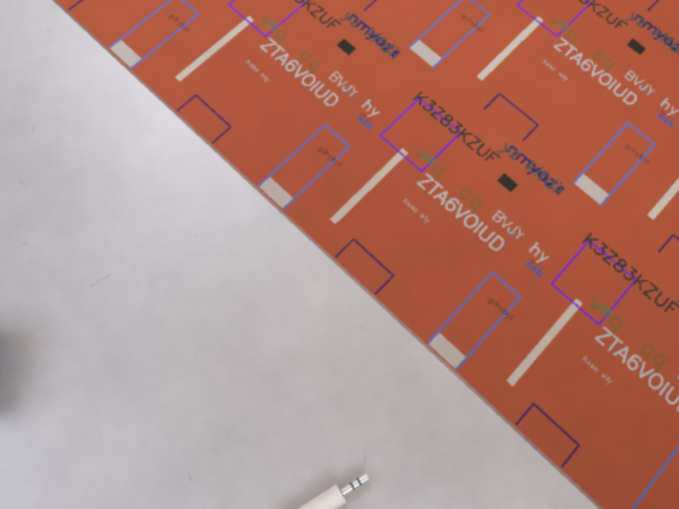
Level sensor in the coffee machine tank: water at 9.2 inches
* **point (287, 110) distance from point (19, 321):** 33 inches.
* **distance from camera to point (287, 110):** 44 inches.
